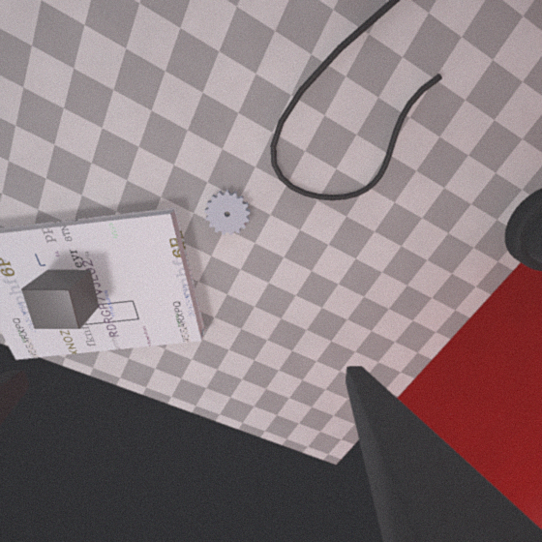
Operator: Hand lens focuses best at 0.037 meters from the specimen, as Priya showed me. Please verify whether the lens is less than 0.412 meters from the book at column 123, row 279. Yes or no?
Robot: yes
